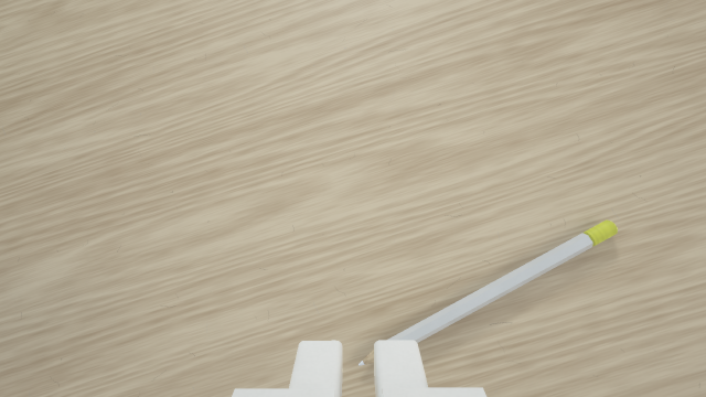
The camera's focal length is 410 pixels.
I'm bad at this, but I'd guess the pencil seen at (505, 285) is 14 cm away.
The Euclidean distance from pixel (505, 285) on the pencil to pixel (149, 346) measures 19.5 cm.
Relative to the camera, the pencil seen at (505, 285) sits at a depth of 20.6 cm.
